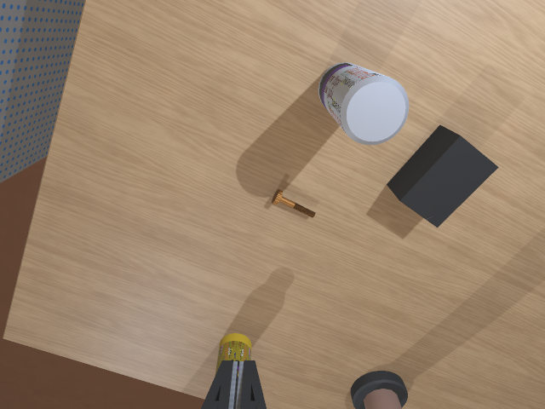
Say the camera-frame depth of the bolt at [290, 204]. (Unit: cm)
44.2
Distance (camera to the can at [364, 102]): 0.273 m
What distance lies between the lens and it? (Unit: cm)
27.3
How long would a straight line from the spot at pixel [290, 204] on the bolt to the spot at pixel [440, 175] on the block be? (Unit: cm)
16.9
